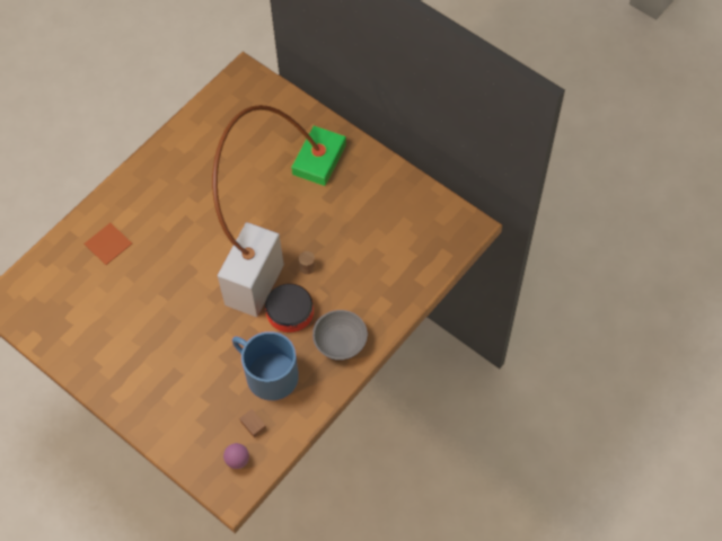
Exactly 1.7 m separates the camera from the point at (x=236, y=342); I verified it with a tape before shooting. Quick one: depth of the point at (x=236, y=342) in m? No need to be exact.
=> 1.7 m
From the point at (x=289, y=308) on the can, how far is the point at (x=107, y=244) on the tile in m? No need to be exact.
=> about 0.3 m
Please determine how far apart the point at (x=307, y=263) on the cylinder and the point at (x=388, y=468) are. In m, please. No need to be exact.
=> about 0.7 m
